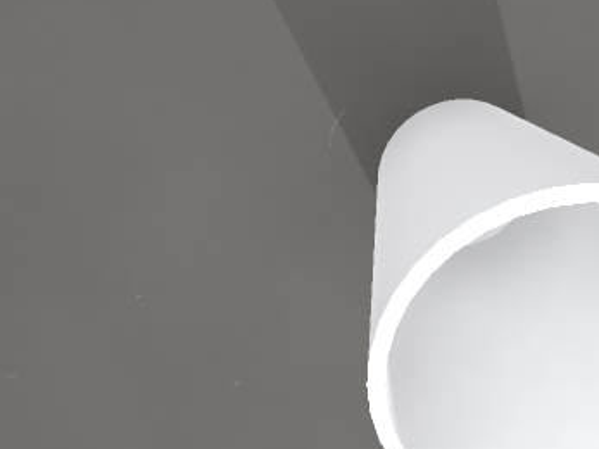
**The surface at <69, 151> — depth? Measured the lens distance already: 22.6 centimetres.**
22.6 centimetres

